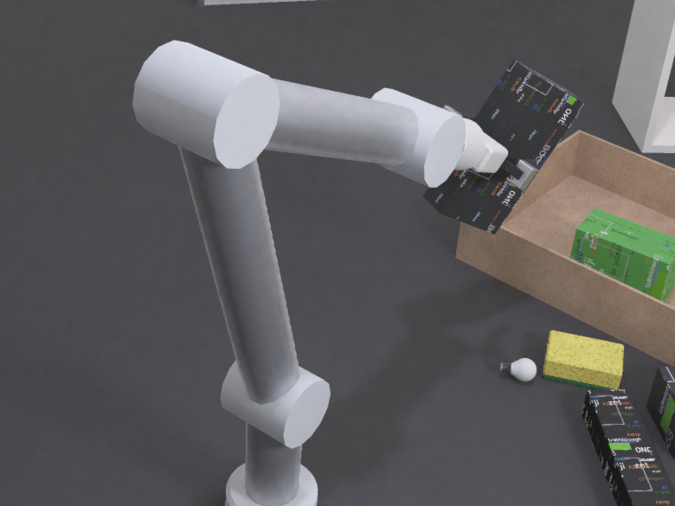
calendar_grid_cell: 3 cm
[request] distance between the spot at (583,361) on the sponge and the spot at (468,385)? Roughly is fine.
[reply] 13 cm
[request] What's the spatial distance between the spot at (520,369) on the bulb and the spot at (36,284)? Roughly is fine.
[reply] 58 cm
